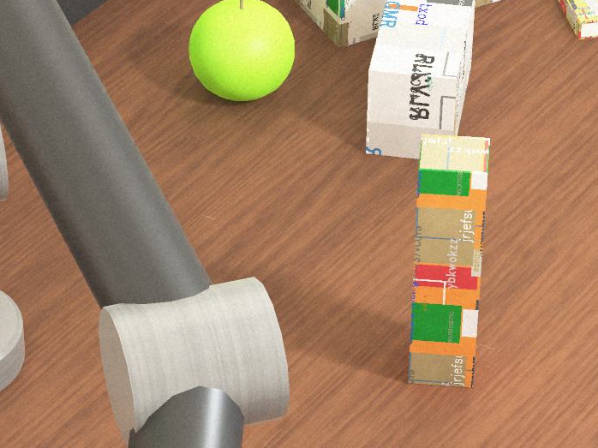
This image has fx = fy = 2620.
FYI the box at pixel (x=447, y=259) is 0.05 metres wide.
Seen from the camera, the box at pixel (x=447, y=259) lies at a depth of 1.97 metres.
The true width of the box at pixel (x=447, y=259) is 0.05 metres.
